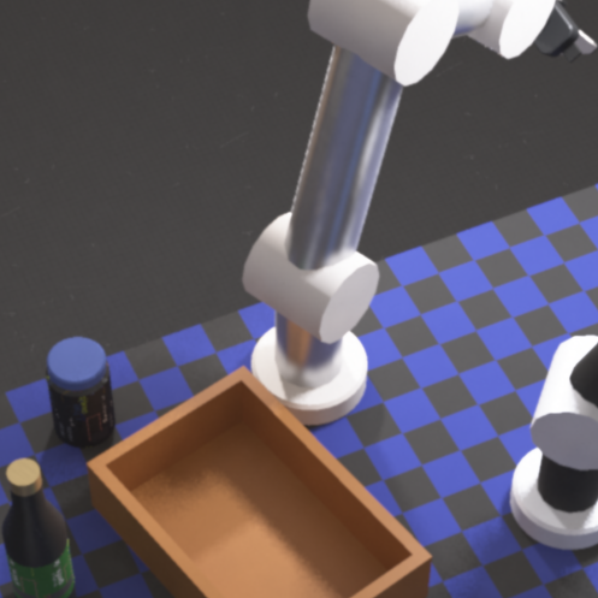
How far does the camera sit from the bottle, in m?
1.89 meters

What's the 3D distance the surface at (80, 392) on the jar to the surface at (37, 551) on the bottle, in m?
0.22 meters

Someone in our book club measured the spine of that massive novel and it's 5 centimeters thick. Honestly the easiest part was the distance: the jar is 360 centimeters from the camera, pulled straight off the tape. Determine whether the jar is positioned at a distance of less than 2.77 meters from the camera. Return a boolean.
false

